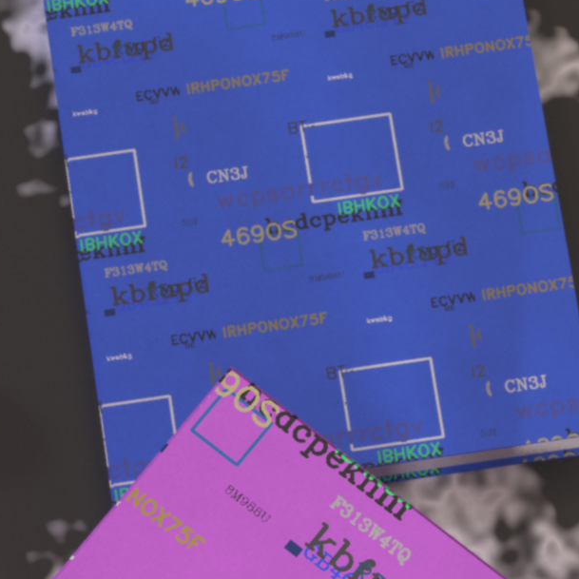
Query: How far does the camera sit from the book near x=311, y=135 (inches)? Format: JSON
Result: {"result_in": 43.9}
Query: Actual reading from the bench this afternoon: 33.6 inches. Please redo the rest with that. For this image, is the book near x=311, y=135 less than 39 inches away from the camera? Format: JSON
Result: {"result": true}
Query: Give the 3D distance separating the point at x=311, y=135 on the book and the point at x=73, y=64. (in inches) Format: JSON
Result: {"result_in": 2.1}
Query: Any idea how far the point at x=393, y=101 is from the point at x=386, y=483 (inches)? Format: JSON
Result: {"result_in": 3.2}
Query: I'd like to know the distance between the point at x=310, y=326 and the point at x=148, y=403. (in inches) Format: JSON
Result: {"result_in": 1.5}
